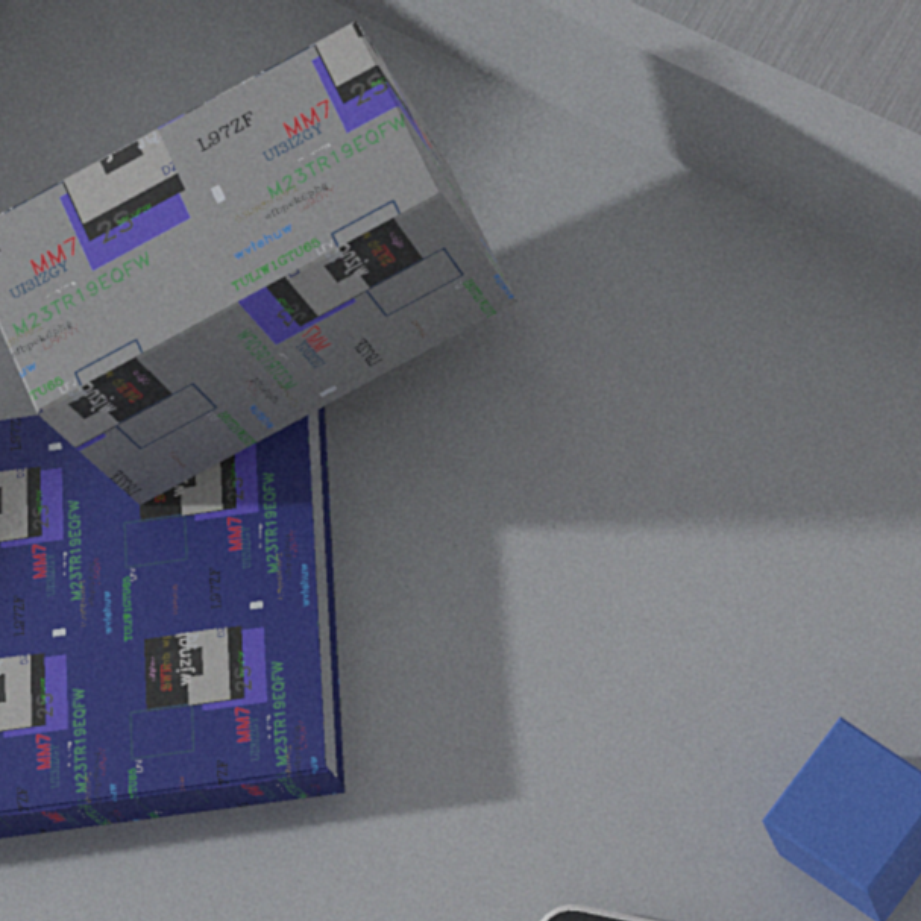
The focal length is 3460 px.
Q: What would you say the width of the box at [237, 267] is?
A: roughly 0.129 m
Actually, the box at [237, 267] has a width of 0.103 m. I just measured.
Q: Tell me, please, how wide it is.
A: 0.103 m
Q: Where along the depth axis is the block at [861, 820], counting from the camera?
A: roughly 0.735 m
